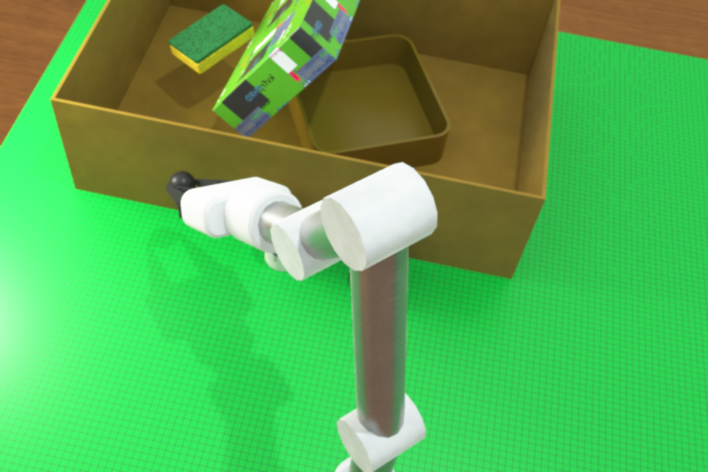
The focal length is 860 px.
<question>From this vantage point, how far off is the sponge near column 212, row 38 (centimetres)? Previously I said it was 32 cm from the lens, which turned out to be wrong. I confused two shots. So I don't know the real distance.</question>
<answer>118 cm</answer>
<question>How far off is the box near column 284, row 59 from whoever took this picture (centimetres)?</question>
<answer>101 cm</answer>
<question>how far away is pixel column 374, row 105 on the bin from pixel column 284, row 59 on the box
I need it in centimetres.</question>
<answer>30 cm</answer>
